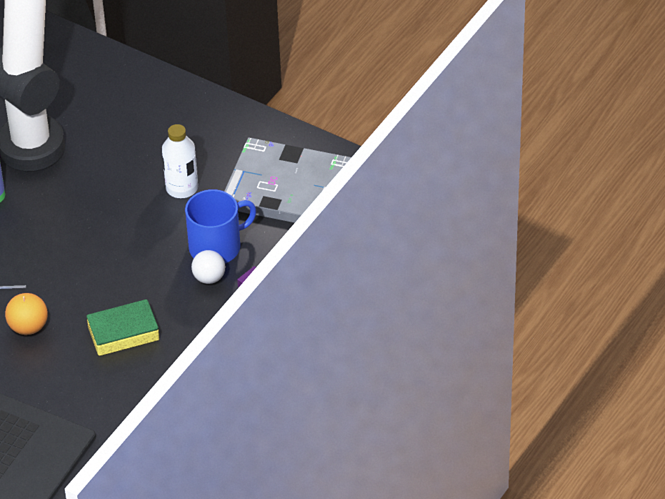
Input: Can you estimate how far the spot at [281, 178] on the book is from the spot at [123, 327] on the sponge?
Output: 1.4 ft.
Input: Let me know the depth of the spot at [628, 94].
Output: 20 ft.
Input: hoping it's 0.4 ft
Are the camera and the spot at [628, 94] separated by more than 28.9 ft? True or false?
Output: False.
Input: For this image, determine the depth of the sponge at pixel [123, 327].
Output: 15.1 ft.
